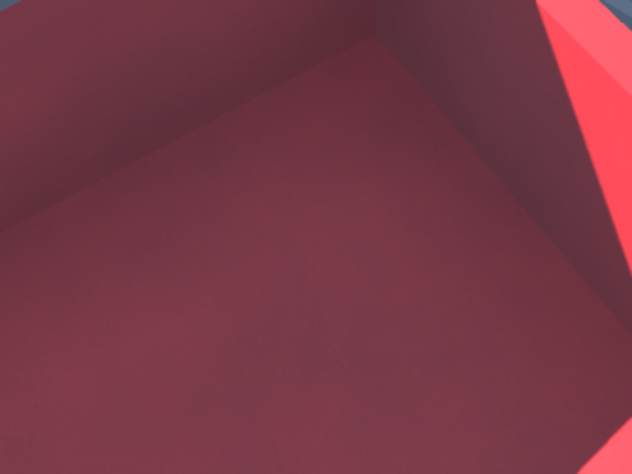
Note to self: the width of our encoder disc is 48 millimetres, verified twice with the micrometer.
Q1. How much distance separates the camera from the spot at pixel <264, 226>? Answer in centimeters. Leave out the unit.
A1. 18.5

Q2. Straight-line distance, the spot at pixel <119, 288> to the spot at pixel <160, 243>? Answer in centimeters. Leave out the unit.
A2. 1.3

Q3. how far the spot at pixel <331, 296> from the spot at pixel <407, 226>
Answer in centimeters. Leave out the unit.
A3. 2.1

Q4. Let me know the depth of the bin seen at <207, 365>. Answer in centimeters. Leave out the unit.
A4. 17.2

